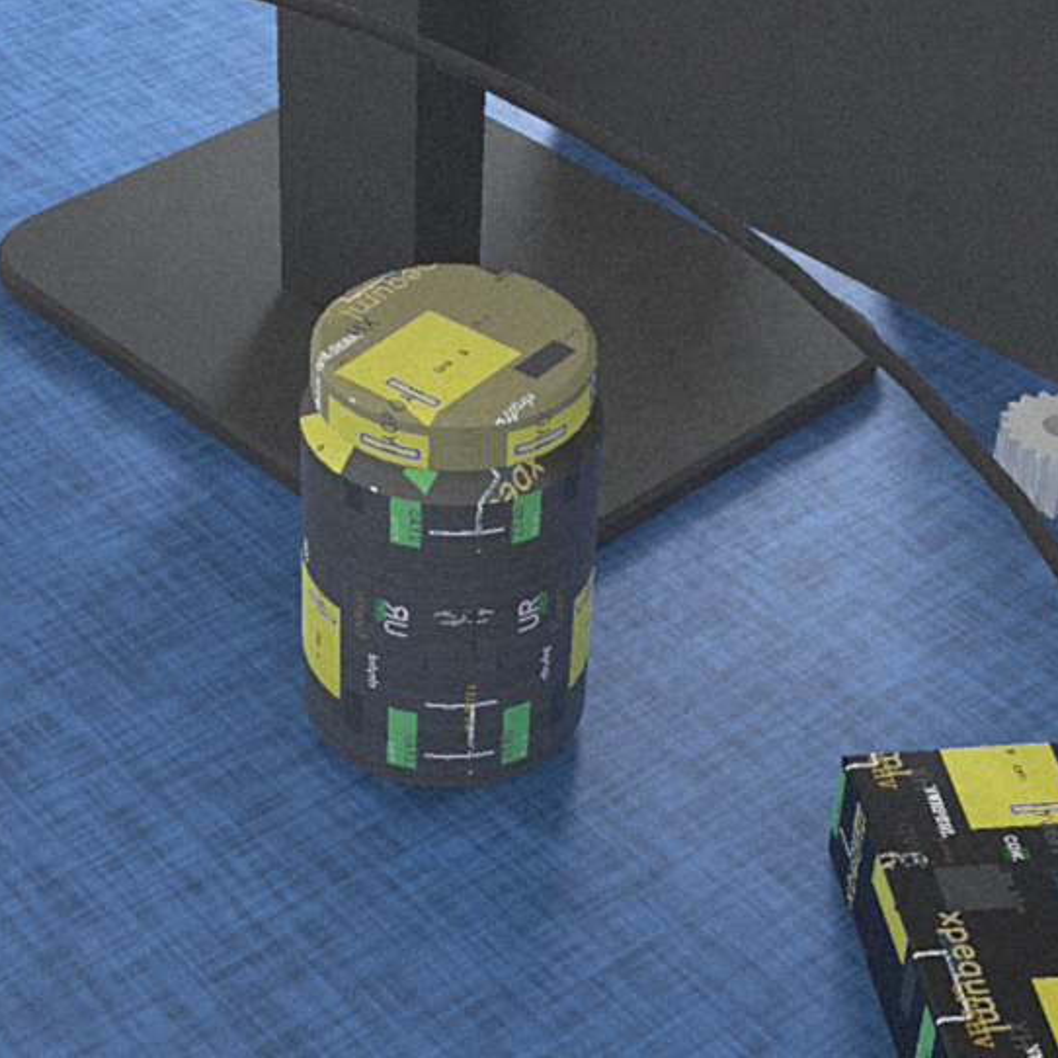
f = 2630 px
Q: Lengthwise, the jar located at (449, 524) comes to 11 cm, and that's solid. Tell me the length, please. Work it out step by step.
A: Real size = 11.0 cm, as given
So the length is 11.0 cm.
